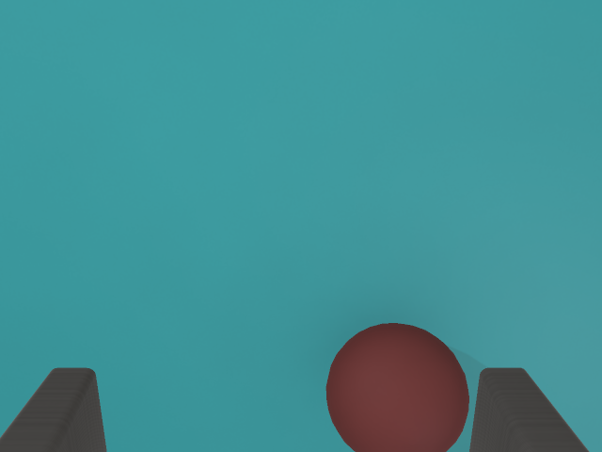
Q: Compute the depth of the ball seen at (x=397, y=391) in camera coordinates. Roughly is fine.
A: Looks like 15 cm.
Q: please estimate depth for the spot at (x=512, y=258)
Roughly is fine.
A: 18 cm or so.
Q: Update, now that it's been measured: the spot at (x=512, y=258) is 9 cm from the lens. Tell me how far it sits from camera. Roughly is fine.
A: The answer is 9 cm.
